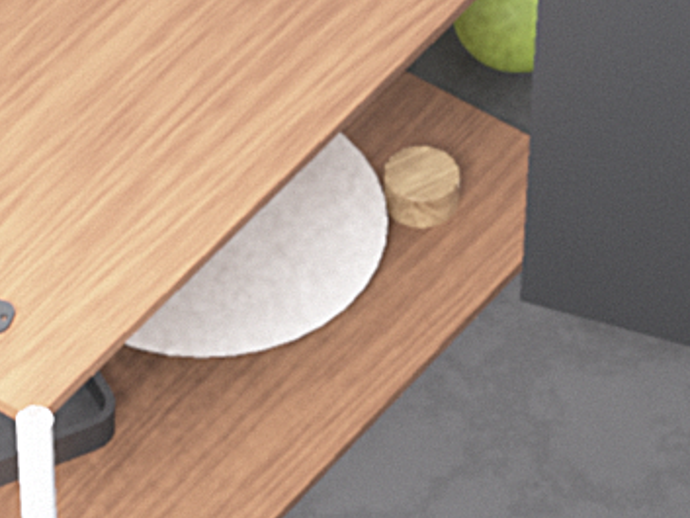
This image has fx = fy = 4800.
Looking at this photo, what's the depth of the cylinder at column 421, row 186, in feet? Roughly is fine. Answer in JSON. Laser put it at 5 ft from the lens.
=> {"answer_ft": 5}
